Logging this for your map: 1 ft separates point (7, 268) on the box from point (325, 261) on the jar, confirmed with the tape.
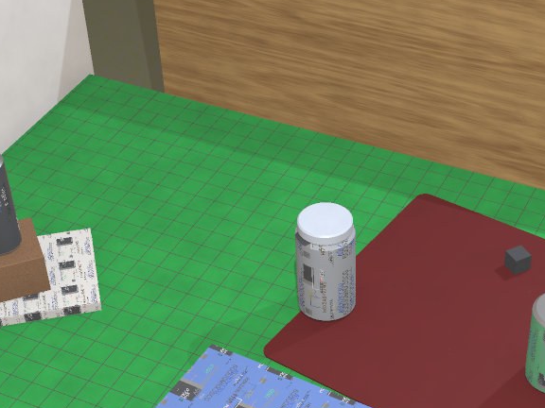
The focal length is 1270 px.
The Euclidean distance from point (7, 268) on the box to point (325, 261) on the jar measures 1 ft.
